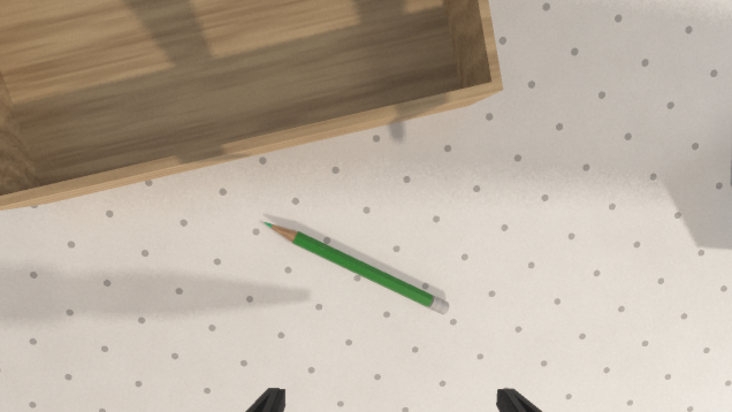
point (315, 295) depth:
7.5 inches
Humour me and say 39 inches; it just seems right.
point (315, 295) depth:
7.5 inches
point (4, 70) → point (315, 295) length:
7.4 inches
